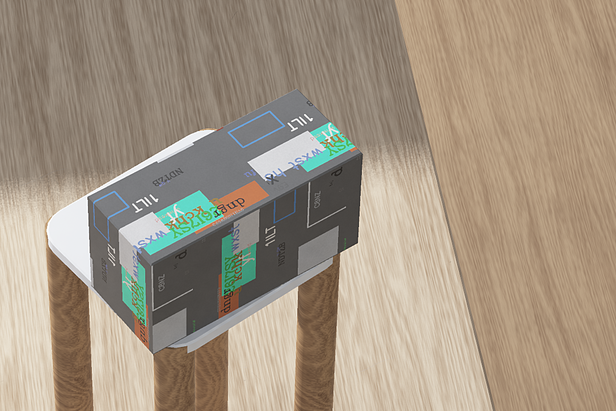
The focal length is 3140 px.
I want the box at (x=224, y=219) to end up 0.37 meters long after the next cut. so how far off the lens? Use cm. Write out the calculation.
Actual size: about 14.8 cm
Opposite edges: (94, 289), (356, 147)
Apparent size = sqrt((356 - 94)^2 + (289 - 147)^2) = 298 px
Distance from the camera = focal length * actual size / apparent size = 3140 * 14.8 / 298 = 155.9 cm
